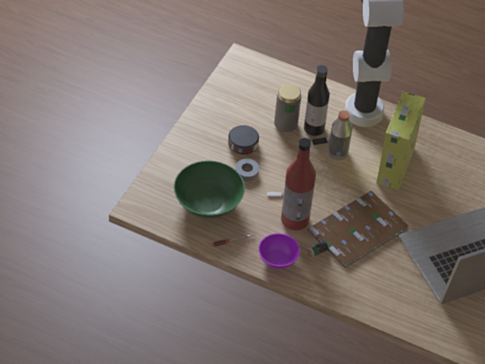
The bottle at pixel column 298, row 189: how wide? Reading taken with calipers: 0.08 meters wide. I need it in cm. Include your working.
Actual size = 8.0 cm (given)
No estimate is needed, so the answer is 8.0 cm.
